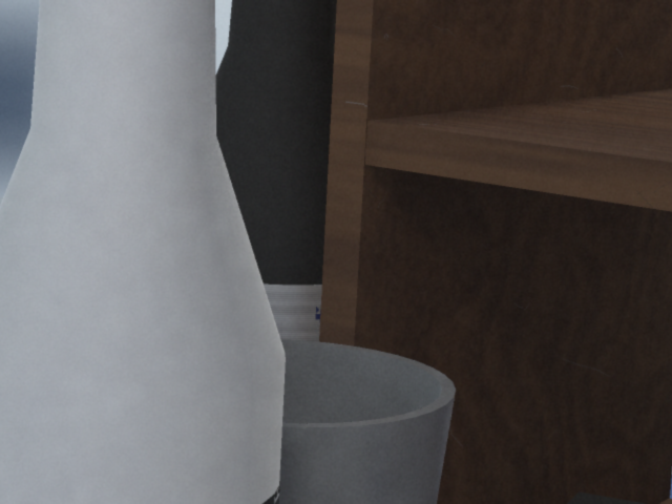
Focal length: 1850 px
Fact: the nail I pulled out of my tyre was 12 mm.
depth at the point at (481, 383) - 550 mm
